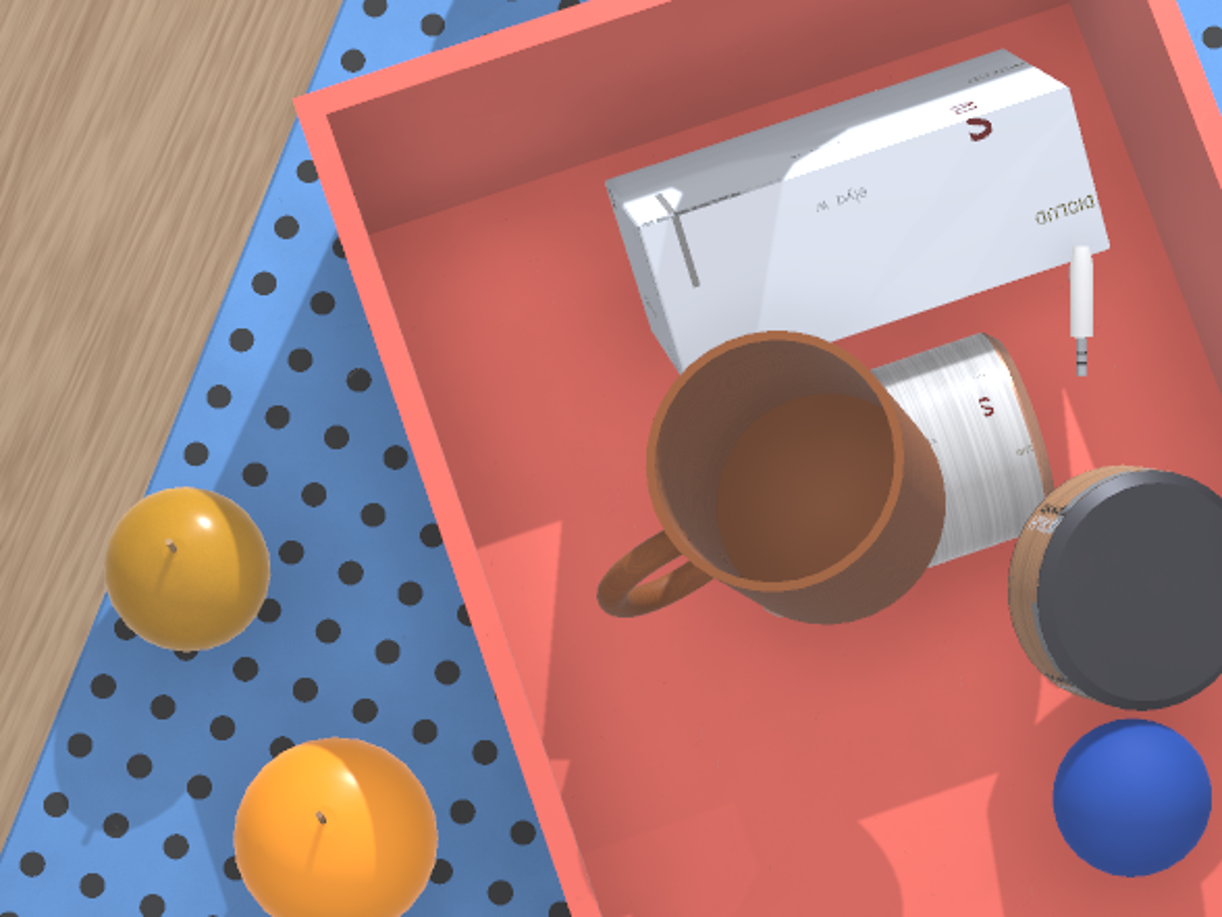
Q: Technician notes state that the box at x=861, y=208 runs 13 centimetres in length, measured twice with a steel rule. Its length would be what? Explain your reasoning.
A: Physical span = 13.0 cm (as stated)
So the length is 13.0 cm.
